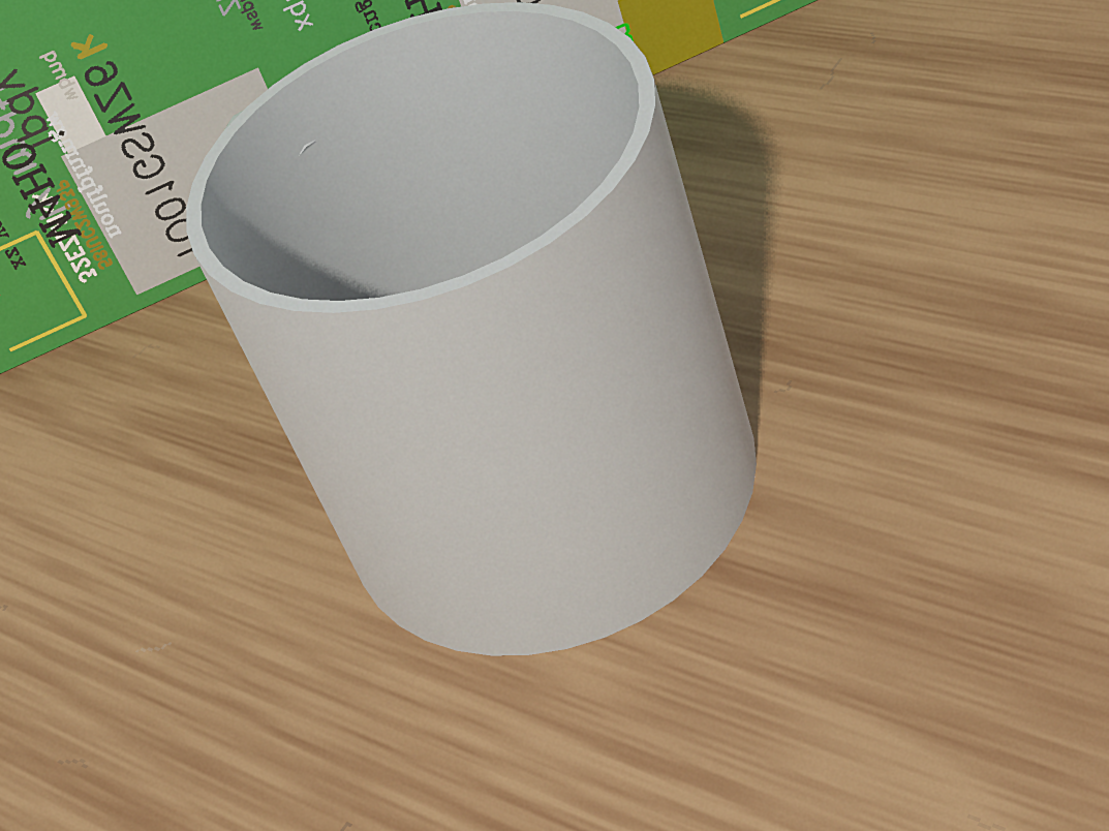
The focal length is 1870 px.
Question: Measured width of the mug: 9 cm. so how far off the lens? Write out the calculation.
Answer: Real size = 9.0 cm (from the question)
Endpoints: (272, 406), (704, 261)
Size in the image = √((704 − 272)² + (406 − 261)²) = 456 px
Distance = focal length × real size ÷ size in the image = 1870 × 9.0 ÷ 456 = 36.9 cm
